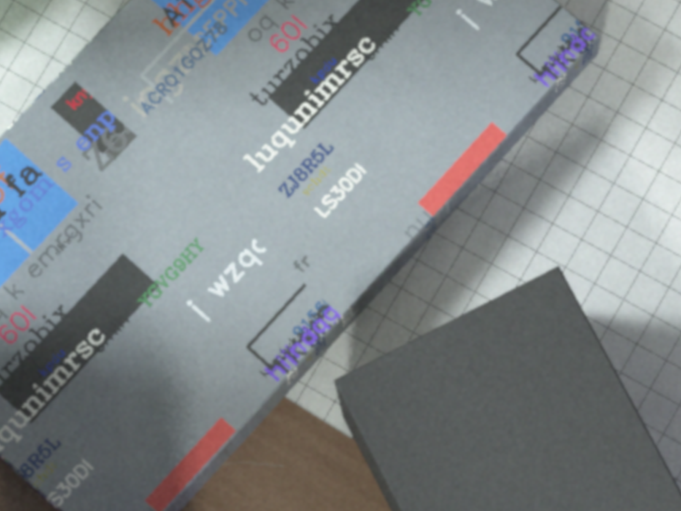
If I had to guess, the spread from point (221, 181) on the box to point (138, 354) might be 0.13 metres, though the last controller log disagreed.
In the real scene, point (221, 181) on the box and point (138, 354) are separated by 0.07 metres, point to point.
